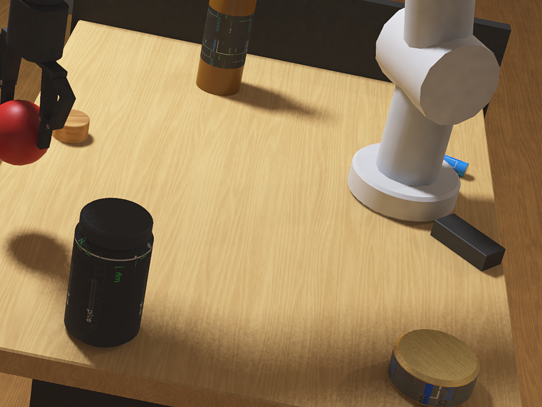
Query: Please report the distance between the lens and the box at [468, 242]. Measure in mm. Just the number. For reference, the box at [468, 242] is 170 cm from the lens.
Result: 1700
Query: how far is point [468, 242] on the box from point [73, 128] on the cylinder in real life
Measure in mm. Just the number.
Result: 559
